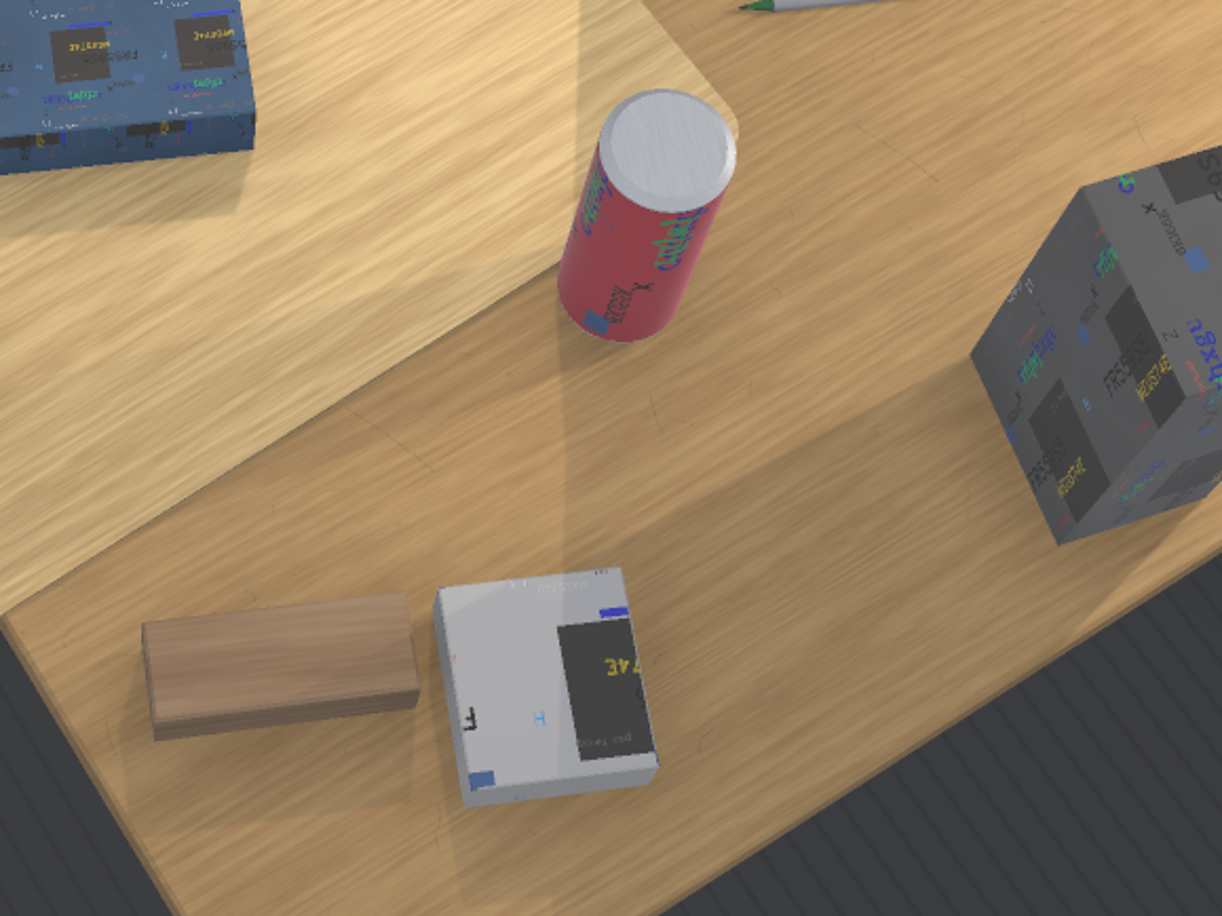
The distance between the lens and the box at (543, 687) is 112.3 cm.
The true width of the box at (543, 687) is 7.7 cm.
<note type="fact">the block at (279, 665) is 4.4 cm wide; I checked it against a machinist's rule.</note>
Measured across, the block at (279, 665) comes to 4.4 cm.
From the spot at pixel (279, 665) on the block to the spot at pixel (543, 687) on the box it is 9.9 cm.
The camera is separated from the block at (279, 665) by 107.7 cm.
